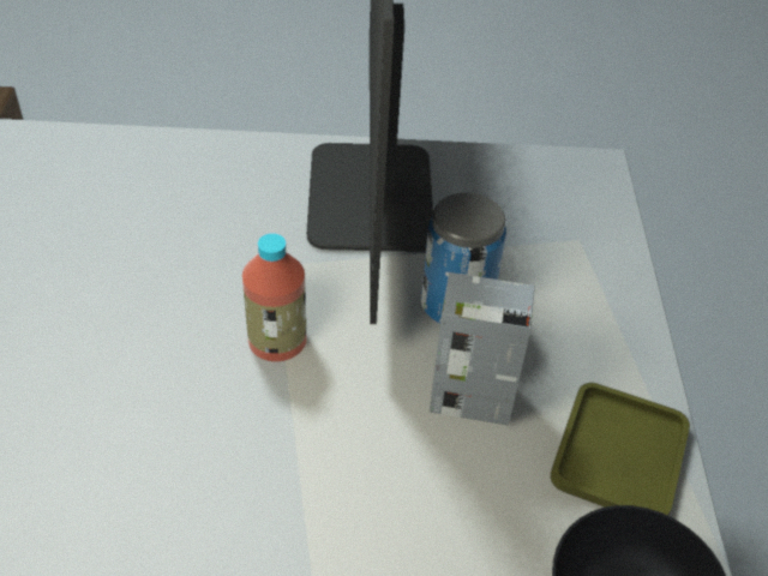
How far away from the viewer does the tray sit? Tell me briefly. Its depth is about 102 cm.
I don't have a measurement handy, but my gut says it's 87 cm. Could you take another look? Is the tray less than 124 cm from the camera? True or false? true
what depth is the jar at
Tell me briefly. Approximately 104 cm.
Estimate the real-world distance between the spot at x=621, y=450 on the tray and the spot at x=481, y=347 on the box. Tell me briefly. ~21 cm
